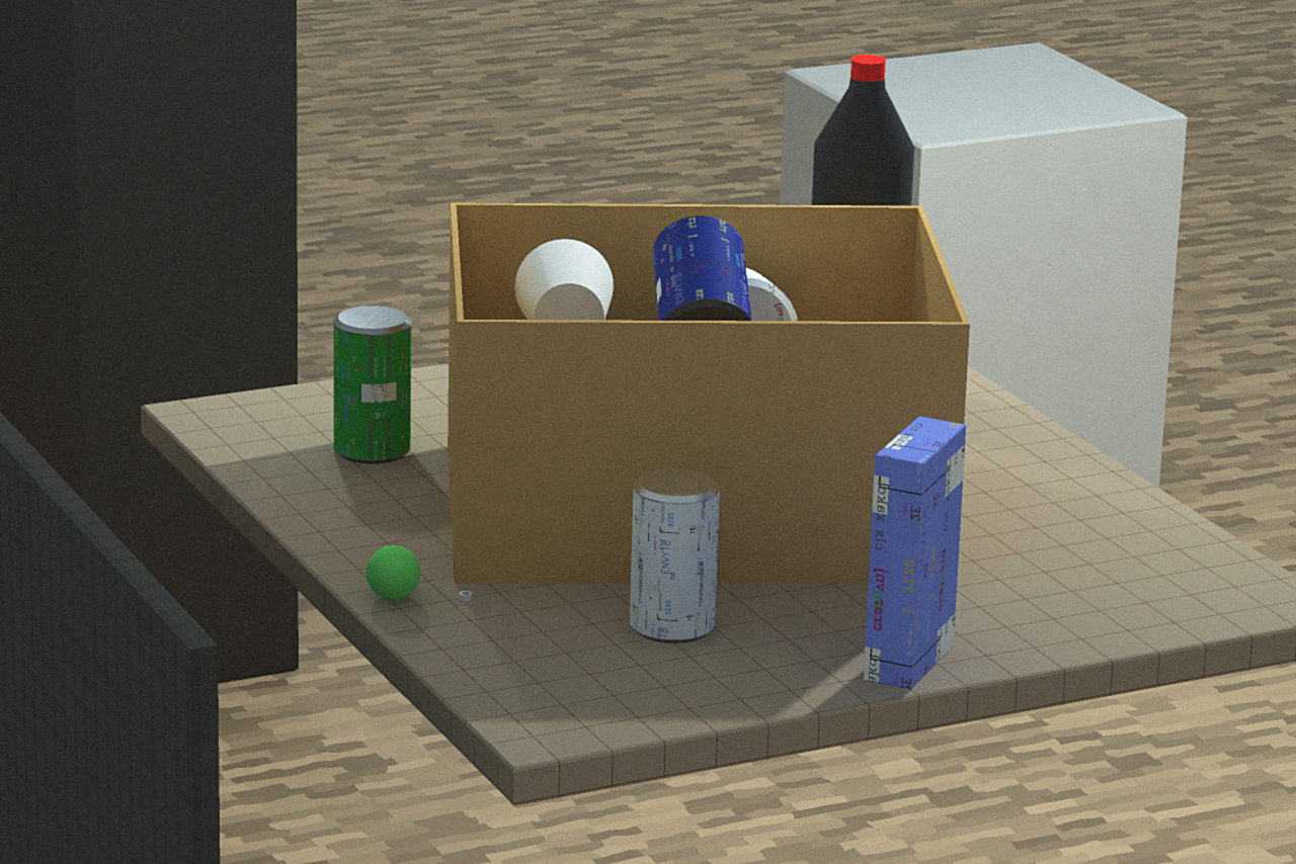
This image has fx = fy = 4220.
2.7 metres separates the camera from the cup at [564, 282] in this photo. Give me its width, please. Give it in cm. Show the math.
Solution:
Depth: about 270.0 cm (as stated)
Endpoints: (516, 278), (612, 280)
Span in the image = sqrt((612 - 516)^2 + (280 - 278)^2) = 96 px
Real span = depth * span in the image / focal length = 270.0 * 96 / 4220 = 6.1 cm
